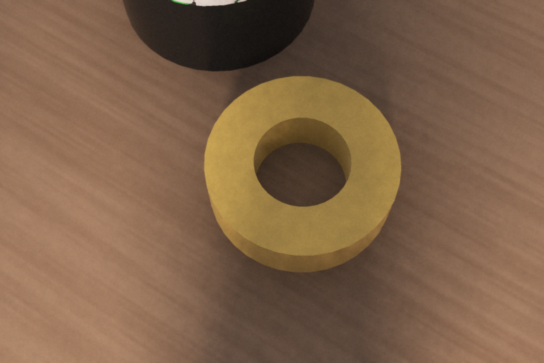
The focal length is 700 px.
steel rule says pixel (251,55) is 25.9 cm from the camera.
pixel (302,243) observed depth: 21.8 cm
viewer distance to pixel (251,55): 25.9 cm
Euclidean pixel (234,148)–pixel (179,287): 4.9 cm
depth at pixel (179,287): 23.2 cm
